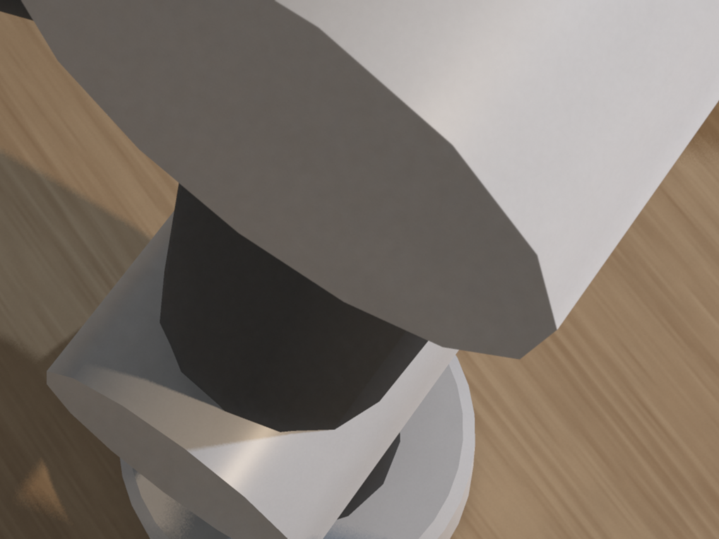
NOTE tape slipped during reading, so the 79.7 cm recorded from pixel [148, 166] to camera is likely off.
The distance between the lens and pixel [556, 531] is 65.1 cm.
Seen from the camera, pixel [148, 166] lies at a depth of 70.5 cm.
